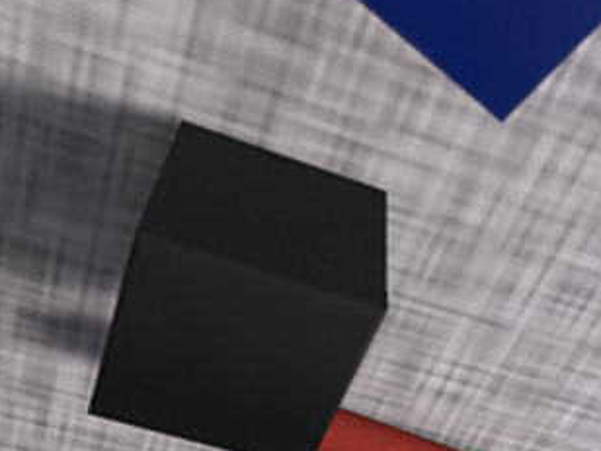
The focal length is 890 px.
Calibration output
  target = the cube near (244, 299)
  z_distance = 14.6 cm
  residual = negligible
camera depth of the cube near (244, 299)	14.6 cm.
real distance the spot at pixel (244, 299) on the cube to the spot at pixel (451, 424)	9 cm.
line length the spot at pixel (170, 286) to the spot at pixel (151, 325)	0.9 cm.
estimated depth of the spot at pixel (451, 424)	21.4 cm.
